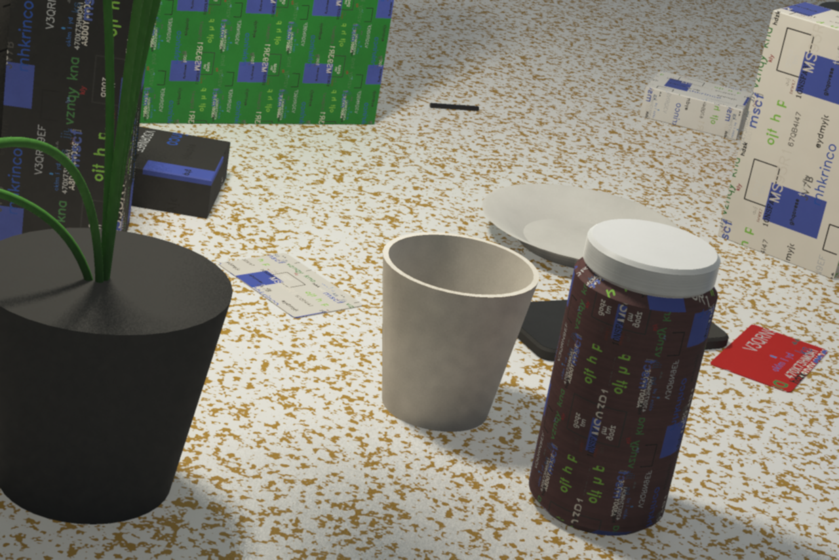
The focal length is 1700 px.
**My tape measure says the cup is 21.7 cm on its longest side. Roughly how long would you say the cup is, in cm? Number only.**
21.7

